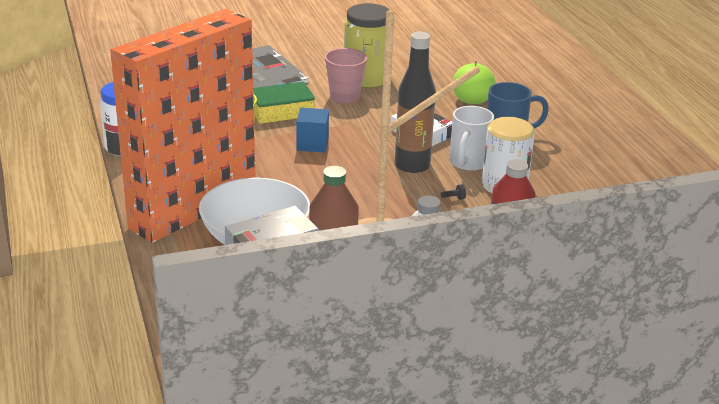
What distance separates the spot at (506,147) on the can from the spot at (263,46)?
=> about 0.67m
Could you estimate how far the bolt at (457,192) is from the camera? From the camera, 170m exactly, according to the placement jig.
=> About 1.75m, going by the photo. Is 170m a typo?
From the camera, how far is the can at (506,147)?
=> about 1.72m
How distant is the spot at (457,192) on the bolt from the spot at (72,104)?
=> about 2.52m
